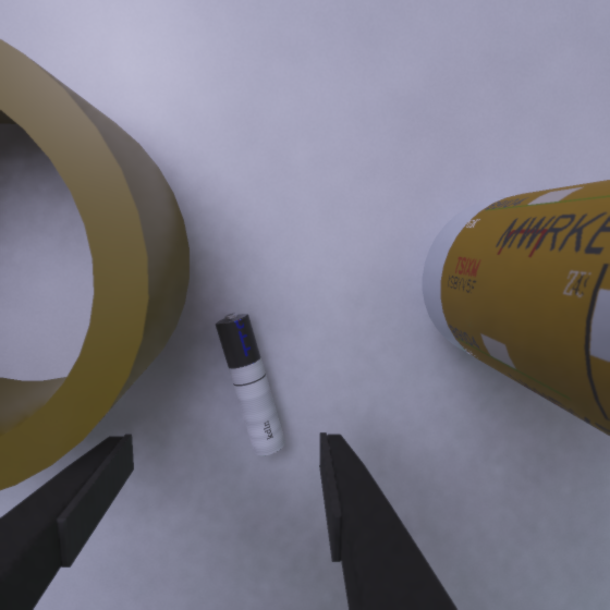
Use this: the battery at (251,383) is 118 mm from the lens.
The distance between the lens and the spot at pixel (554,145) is 125 mm.
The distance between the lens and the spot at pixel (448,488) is 140 mm.
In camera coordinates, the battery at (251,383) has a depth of 118 mm.
